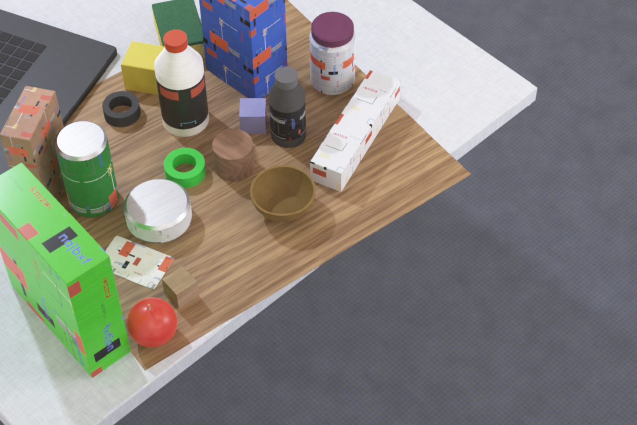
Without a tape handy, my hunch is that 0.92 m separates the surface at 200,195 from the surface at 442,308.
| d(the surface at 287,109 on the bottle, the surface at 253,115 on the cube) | 0.07 m |
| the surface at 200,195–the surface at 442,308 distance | 0.89 m |
